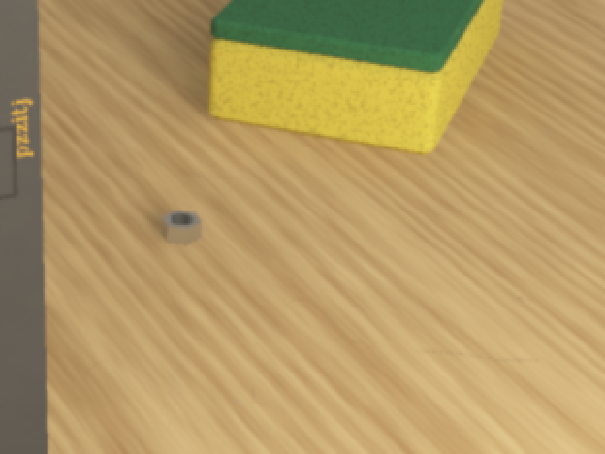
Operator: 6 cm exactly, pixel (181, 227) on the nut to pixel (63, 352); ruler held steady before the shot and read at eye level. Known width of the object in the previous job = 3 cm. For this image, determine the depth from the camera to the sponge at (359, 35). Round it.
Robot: 48 cm
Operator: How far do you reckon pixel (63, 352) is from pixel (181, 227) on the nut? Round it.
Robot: 6 cm
